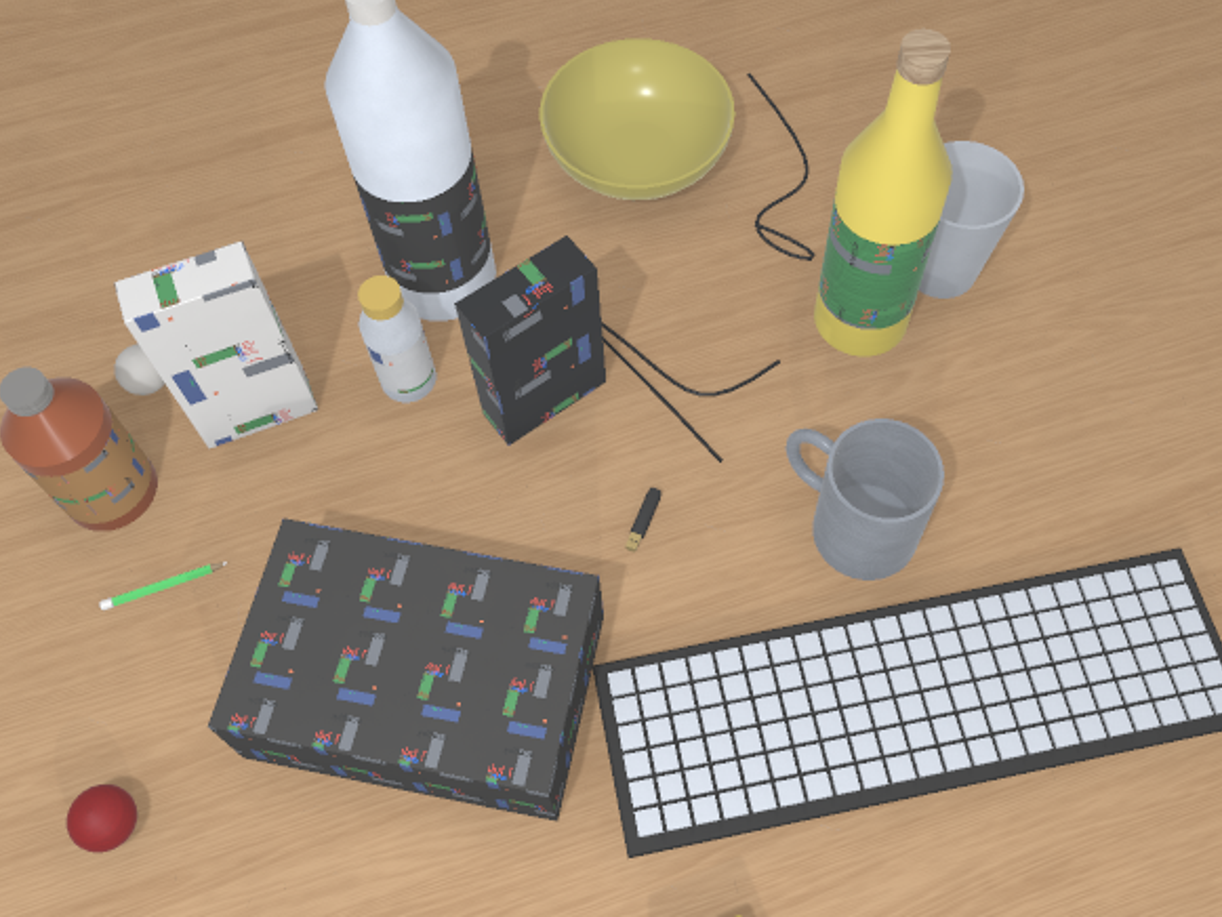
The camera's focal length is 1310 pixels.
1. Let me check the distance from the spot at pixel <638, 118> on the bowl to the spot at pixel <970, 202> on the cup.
0.303 meters.
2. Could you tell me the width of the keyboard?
0.127 meters.
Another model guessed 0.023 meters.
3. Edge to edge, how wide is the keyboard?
0.127 meters.
